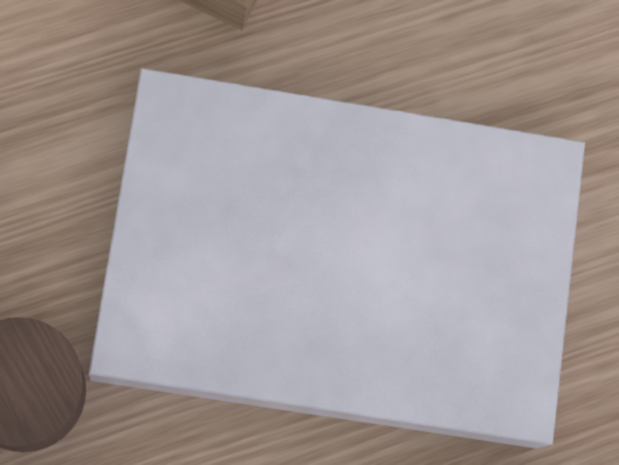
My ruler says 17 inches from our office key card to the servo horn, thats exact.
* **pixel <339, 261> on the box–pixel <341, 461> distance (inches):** 4
